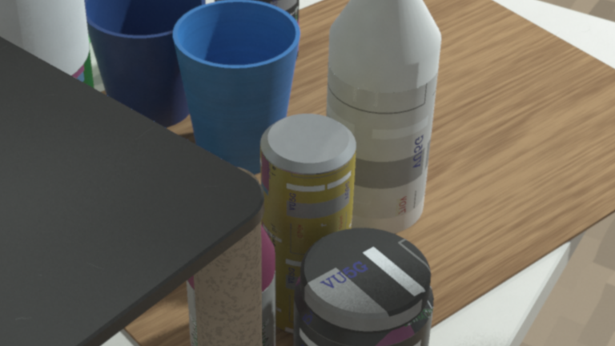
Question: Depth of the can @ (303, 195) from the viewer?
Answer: About 64.4 centimetres.

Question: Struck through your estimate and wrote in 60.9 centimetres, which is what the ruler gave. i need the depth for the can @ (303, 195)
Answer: According to the information above, 60.9 centimetres.

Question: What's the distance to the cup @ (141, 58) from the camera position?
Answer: 77.9 centimetres from the camera.

